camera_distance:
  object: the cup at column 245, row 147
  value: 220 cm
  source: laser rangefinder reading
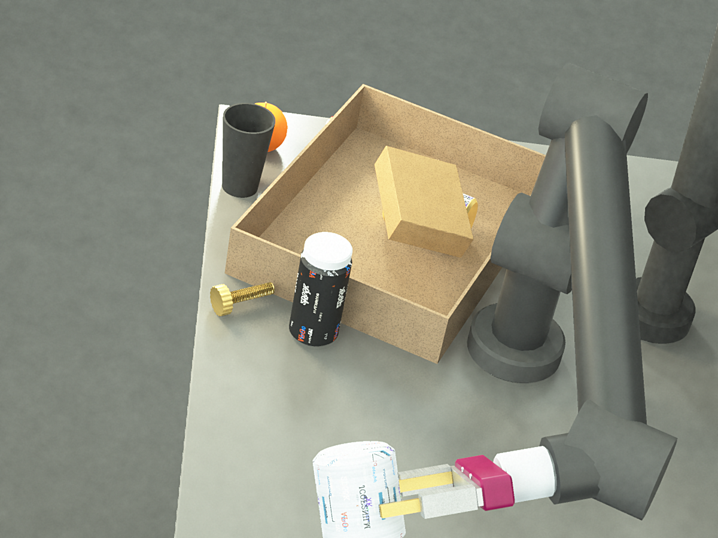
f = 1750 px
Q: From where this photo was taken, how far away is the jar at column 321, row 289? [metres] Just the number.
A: 2
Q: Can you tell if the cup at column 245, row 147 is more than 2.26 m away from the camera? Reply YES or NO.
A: NO
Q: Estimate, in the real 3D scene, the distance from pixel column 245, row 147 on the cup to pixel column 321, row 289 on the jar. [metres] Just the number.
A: 0.28
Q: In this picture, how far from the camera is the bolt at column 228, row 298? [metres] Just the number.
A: 2.06
